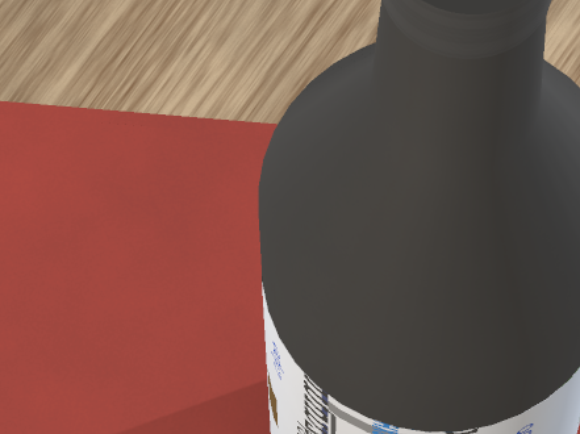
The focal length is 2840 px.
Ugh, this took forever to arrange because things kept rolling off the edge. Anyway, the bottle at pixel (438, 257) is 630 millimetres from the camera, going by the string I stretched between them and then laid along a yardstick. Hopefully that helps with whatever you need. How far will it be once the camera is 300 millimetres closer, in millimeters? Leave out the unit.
330

